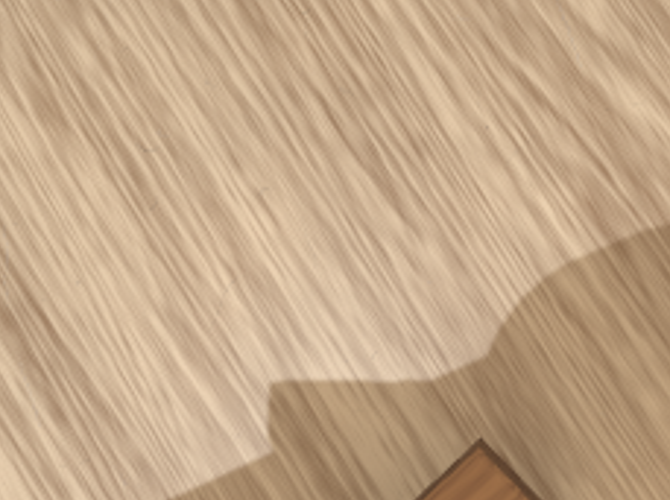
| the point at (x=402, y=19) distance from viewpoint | 29 centimeters. |
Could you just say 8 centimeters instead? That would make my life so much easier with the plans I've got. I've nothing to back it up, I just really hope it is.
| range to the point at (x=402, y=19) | 29 centimeters. |
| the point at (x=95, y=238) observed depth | 31 centimeters. |
